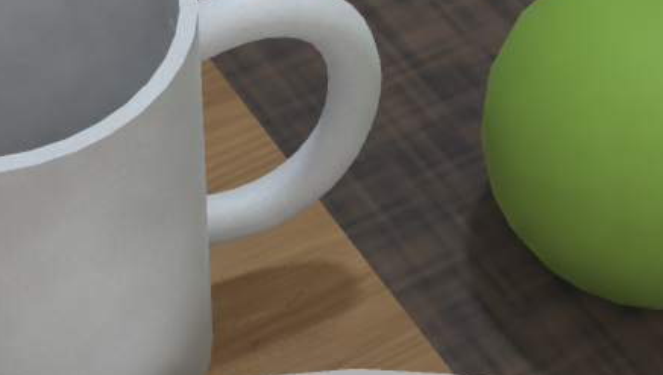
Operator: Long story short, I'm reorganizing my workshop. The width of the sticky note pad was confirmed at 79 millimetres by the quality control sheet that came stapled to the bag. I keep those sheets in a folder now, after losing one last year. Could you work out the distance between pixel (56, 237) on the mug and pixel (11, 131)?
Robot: Around 81 millimetres
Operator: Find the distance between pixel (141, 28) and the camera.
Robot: Around 301 millimetres
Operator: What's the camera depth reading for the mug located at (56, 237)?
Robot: Around 260 millimetres
